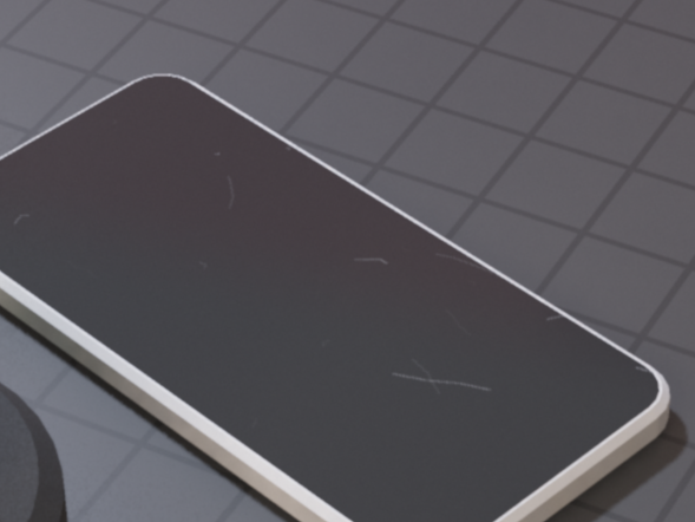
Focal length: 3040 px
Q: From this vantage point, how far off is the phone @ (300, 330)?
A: 593 mm.
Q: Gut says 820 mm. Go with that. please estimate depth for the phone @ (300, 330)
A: 593 mm.
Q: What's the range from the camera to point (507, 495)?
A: 557 mm.
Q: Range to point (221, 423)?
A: 573 mm.
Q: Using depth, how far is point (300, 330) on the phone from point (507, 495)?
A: 60 mm.
